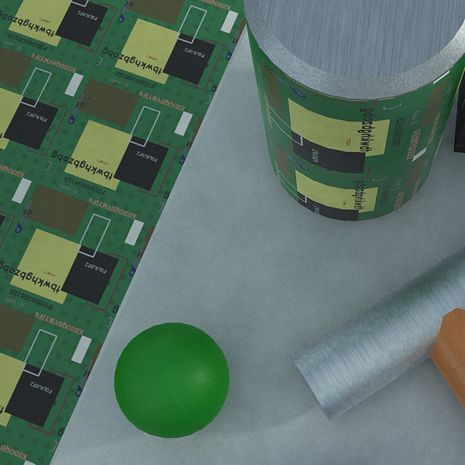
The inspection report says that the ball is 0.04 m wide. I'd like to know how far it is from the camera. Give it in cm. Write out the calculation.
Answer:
Physical size = 4.0 cm, as given
Opposite edges: (114, 380), (229, 380)
Size in pixels = 229 − 114 = 115 px
Focal length ≈ 890 px
Depth = focal length × physical size ÷ size in pixels = 890 × 4.0 ÷ 115 = 31.0 cm
